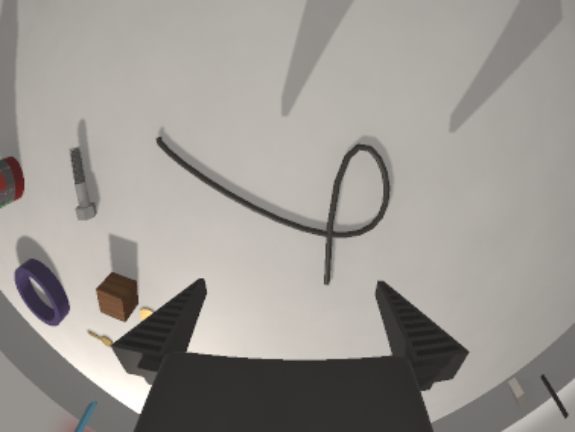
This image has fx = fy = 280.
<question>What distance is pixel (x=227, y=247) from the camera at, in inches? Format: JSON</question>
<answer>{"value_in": 9}</answer>
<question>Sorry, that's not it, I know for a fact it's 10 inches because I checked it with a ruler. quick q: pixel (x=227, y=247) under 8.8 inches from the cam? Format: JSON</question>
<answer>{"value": false}</answer>
